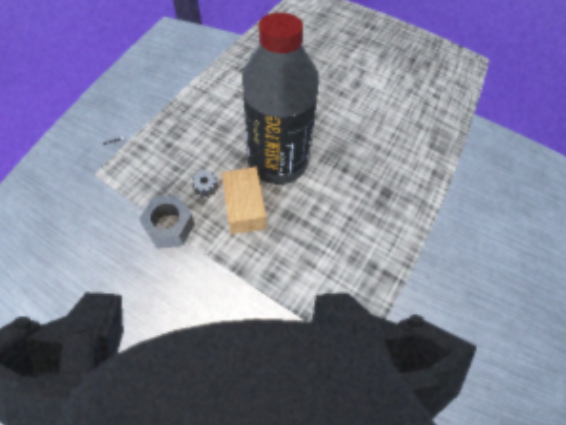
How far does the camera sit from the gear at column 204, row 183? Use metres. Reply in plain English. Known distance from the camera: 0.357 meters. It's 0.357 meters away.
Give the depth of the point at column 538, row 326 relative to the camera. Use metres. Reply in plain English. It's 0.303 meters away.
